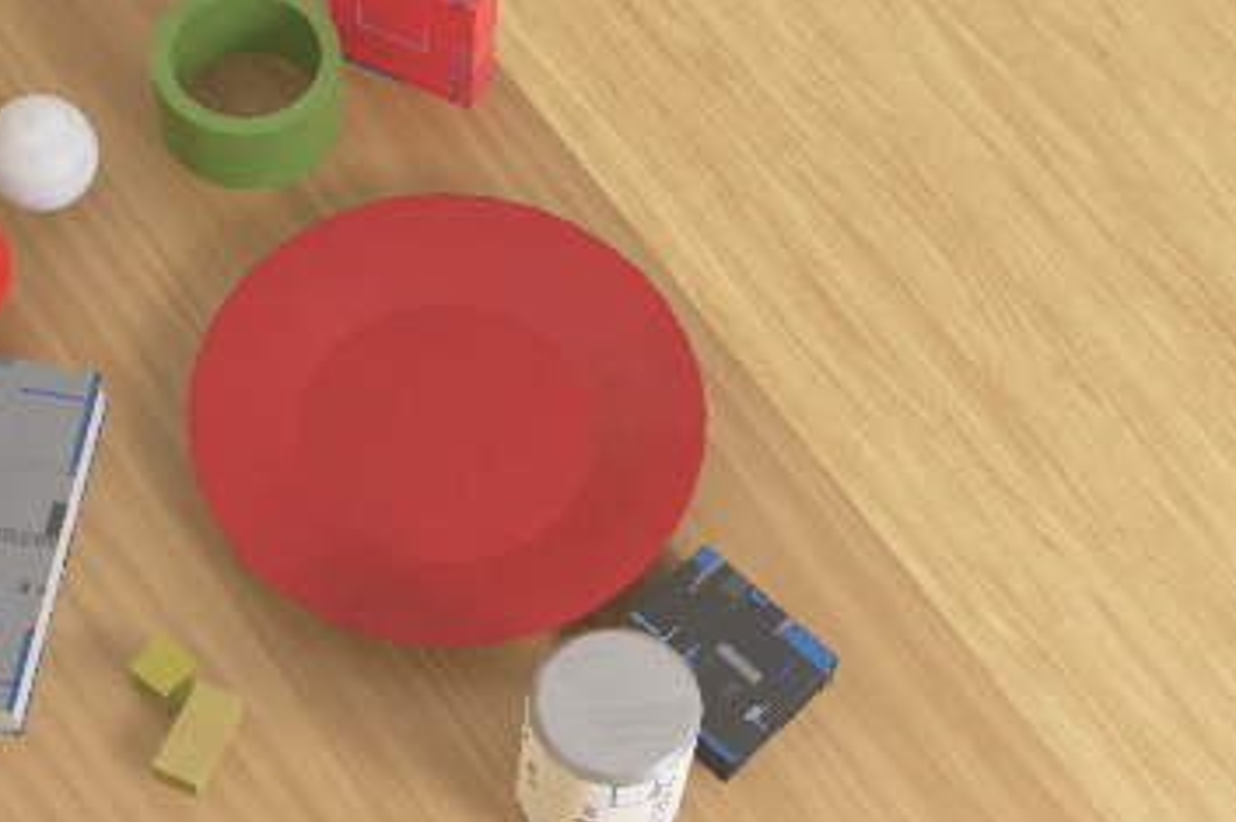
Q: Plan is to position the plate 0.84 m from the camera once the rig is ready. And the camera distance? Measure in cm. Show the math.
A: Real size: about 24.9 cm
Endpoints: (187, 419), (705, 419)
Apparent size = 705 - 187 = 518 px
Focal length: about 2750 px
Distance from the camera = focal length * real size / apparent size = 2750 * 24.9 / 518 = 132.2 cm
